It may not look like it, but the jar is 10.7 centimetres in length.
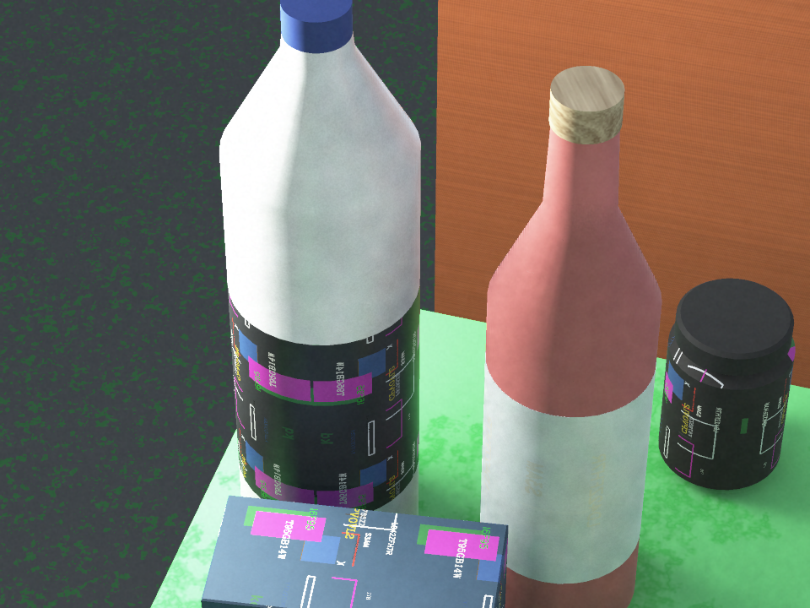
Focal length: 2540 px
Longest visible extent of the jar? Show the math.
Physical size = 10.7 cm (your figure)
Answer: 10.7 cm
